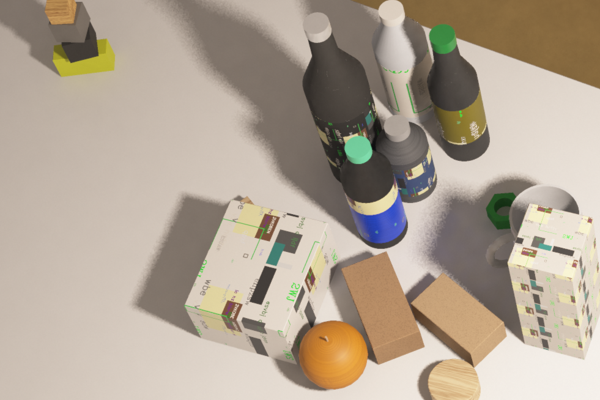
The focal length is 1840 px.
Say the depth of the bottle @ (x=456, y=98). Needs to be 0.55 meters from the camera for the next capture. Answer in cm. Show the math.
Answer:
Physical size: about 5.8 cm
Endpoints: (430, 97), (479, 87)
Apparent size = sqrt((479 - 430)^2 + (97 - 87)^2) = 50 px
Depth = focal length * physical size / apparent size = 1840 * 5.8 / 50 = 213.4 cm
